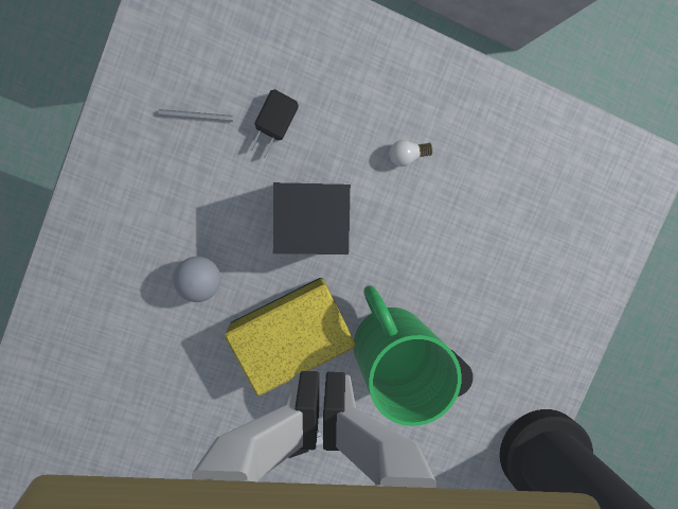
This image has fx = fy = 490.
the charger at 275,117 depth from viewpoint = 420 mm.
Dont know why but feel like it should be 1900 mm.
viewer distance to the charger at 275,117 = 420 mm.
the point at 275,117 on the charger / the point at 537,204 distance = 259 mm.
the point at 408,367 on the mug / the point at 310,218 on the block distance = 184 mm.
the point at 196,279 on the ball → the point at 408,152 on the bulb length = 211 mm.
